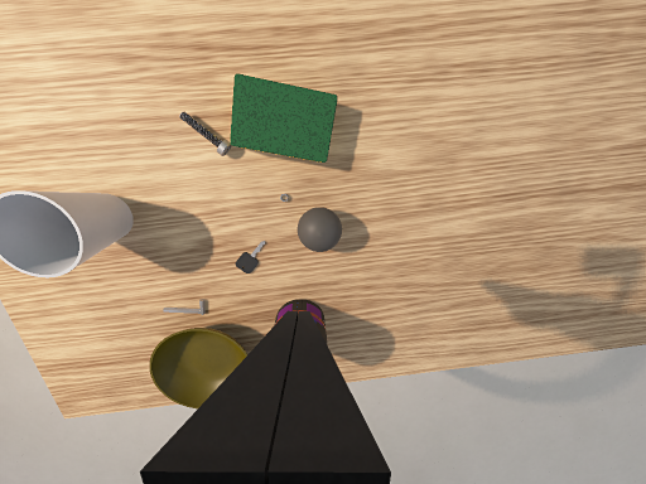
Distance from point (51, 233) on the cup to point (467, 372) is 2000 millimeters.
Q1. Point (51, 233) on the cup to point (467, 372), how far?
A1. 2000 millimeters.

